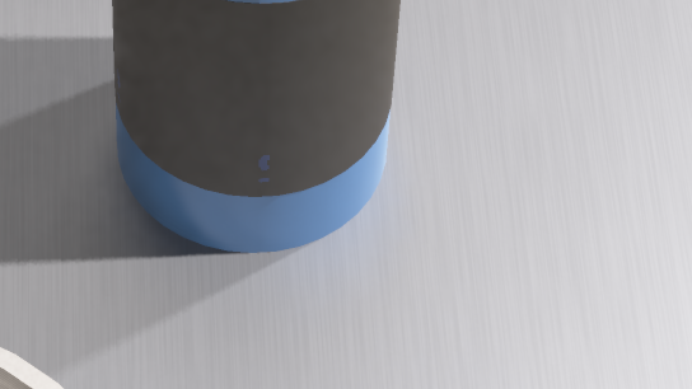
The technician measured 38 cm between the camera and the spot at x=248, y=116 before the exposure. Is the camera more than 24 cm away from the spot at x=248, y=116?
yes
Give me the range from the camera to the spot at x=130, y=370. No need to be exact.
approx. 39 cm
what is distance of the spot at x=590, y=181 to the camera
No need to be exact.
approx. 41 cm
